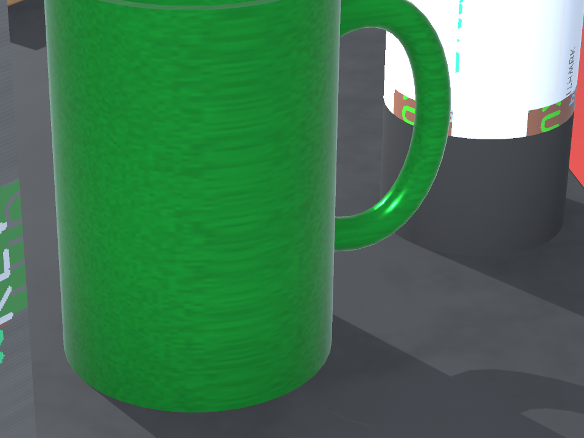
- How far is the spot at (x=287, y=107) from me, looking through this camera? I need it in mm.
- 424 mm
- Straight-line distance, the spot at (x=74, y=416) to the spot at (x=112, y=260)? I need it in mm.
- 45 mm
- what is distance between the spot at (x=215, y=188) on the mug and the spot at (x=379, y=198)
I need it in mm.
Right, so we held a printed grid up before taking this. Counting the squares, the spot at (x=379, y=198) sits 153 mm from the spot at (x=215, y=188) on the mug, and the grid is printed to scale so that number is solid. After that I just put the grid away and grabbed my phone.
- 153 mm
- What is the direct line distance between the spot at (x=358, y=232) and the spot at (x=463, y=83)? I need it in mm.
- 59 mm
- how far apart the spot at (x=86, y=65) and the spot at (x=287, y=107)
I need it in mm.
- 51 mm
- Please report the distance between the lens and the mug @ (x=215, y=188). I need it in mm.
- 425 mm
